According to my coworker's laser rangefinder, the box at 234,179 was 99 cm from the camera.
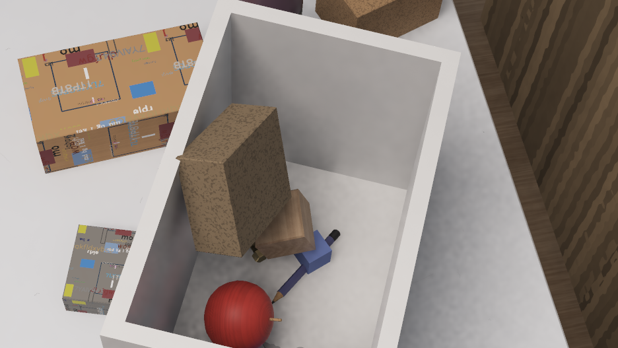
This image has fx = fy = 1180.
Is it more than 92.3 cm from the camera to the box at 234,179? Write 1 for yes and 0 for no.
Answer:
1
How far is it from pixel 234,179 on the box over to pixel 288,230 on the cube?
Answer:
17.1 cm
